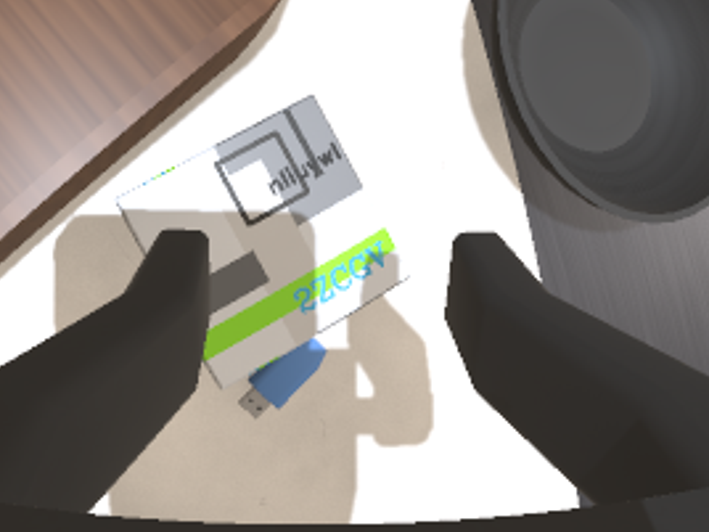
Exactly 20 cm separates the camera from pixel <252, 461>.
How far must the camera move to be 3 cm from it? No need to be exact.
Going by the figure you gave, it's 17 cm.

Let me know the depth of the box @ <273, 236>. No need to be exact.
The camera sees the box @ <273, 236> at a depth of 18 cm.

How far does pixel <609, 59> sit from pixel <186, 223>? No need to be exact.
The segment joining pixel <186, 223> and pixel <609, 59> has a length of 15 cm.

